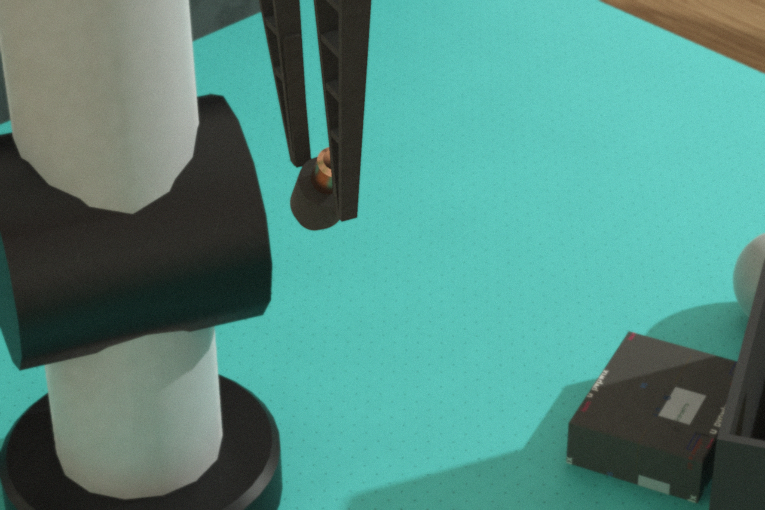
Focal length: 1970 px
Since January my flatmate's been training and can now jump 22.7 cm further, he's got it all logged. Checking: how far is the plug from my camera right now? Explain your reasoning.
Real span ≈ 2.1 cm
Edge pixels: (307, 161), (316, 230)
Apparent span = √((316 − 307)² + (230 − 161)²) = 70 px
Distance from the camera = focal length × real span ÷ apparent span = 1970 × 2.1 ÷ 70 = 59.1 cm
